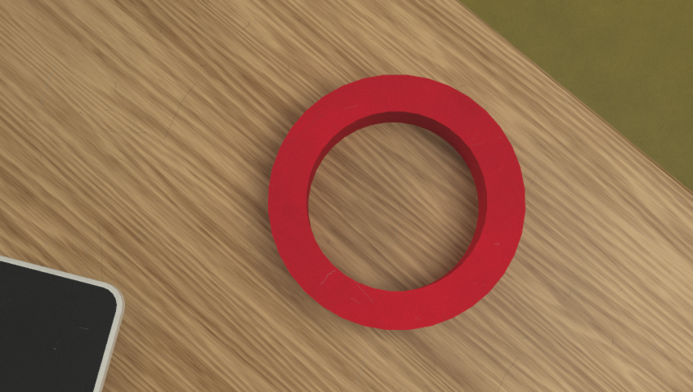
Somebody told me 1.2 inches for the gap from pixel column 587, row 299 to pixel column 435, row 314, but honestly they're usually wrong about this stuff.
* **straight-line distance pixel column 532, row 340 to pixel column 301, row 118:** 5.5 inches
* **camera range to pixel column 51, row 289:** 15.2 inches
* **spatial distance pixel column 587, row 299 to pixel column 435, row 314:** 2.9 inches
